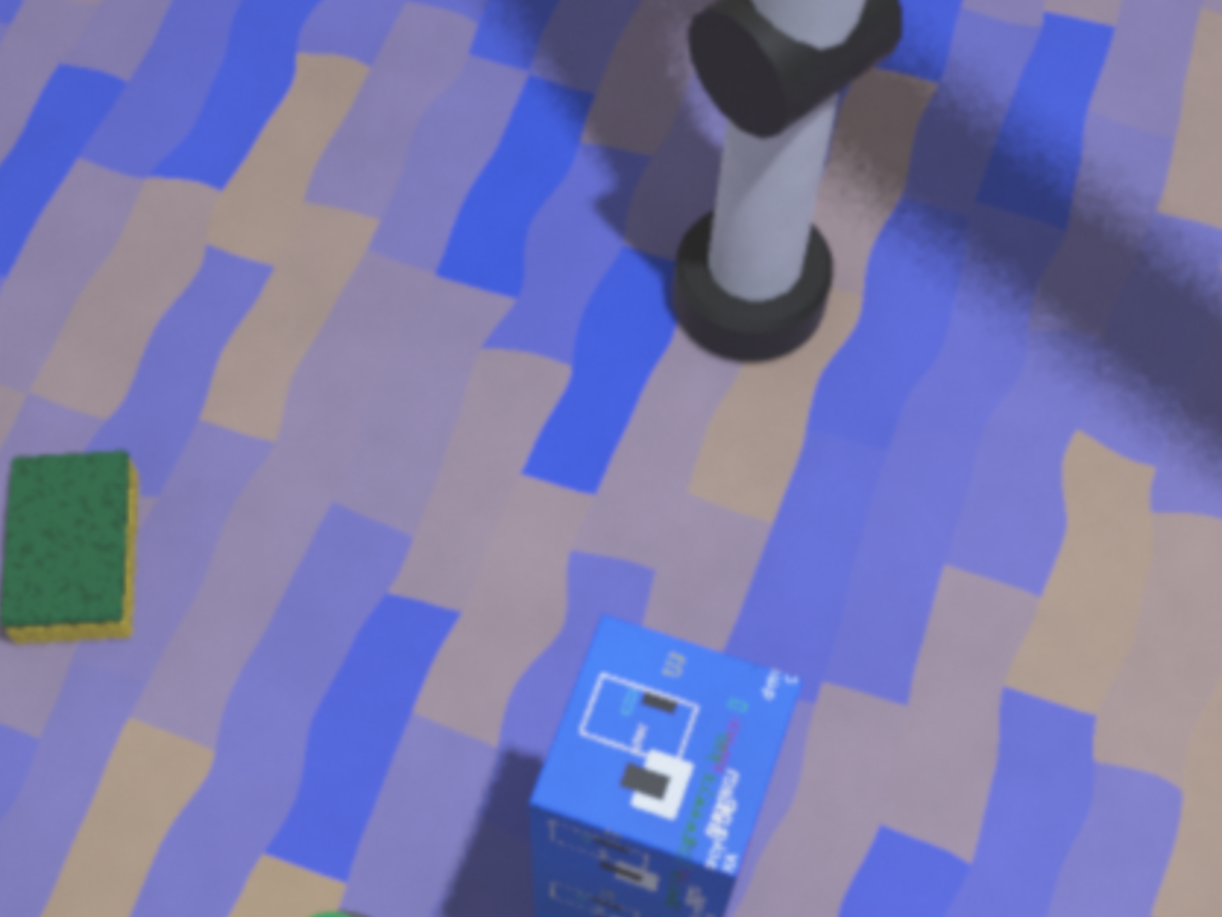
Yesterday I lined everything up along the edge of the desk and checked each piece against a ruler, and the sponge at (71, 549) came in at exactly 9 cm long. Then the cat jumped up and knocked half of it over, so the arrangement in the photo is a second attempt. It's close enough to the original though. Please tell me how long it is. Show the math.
Physical span ≈ 9.0 cm, as given
There's nothing to calculate: the length is 9.0 cm.
